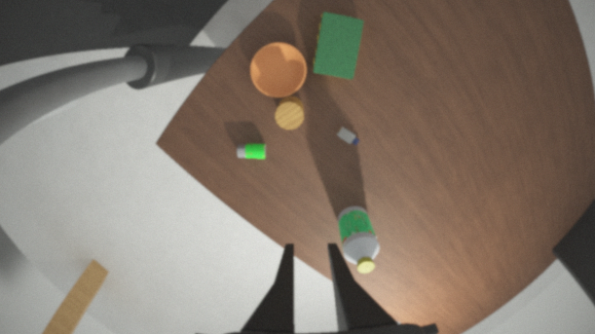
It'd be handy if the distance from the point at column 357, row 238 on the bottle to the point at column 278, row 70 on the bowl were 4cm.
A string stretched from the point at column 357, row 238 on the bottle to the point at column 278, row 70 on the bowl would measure 33cm.
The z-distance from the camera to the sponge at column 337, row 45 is 35cm.
